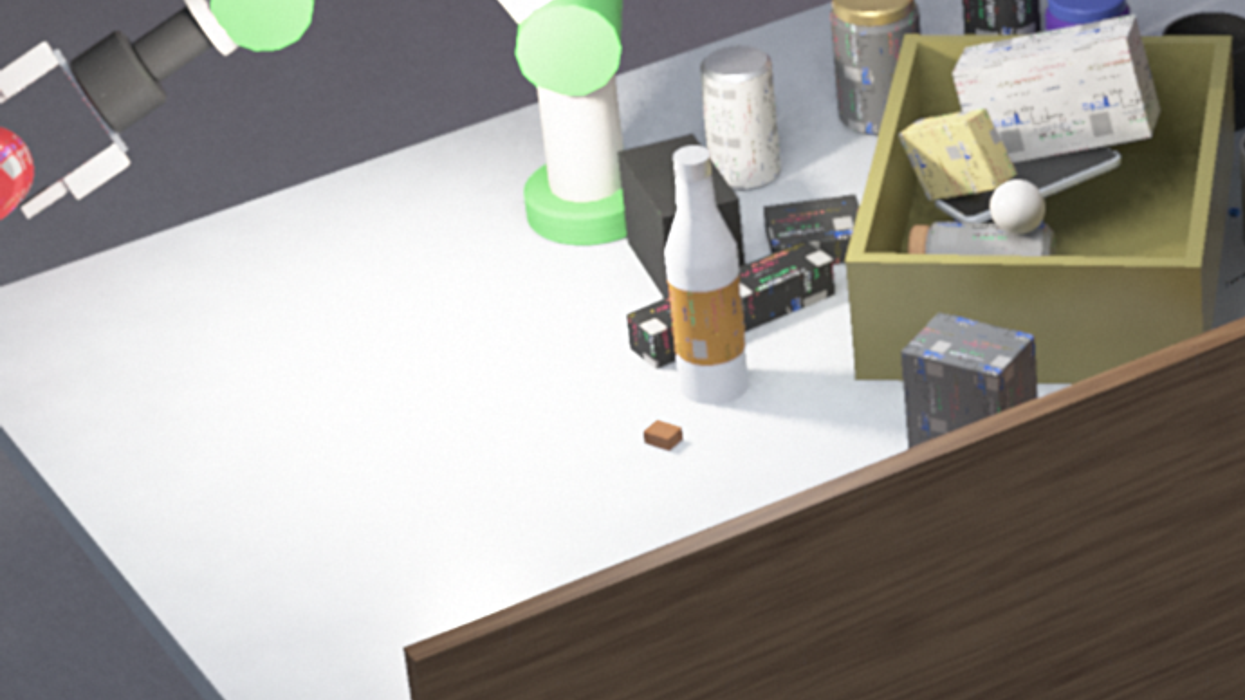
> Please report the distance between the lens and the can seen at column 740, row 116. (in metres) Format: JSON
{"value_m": 4.06}
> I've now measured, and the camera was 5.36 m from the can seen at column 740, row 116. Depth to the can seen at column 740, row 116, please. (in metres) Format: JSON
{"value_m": 5.36}
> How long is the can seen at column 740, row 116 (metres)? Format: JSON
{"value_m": 0.18}
